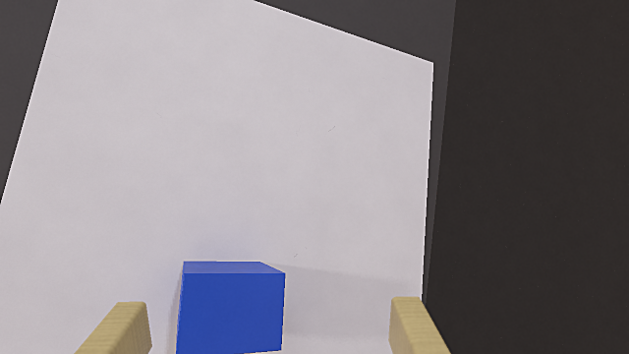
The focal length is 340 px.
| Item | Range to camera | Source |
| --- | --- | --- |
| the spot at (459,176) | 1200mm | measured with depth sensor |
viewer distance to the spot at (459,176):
1200mm
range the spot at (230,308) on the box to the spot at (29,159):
165mm
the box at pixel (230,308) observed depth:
185mm
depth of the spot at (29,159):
220mm
